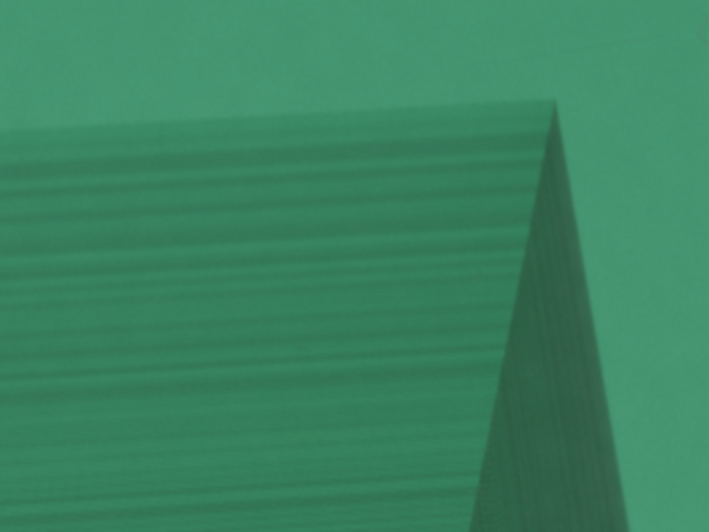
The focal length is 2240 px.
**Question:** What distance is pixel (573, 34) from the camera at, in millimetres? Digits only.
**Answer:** 151

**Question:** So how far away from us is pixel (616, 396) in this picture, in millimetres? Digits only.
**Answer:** 138

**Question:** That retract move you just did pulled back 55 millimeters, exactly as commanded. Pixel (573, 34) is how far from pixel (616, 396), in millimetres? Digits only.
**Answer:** 27

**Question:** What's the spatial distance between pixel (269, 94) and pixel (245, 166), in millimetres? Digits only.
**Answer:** 7

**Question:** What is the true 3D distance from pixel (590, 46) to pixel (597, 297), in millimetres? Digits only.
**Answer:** 19

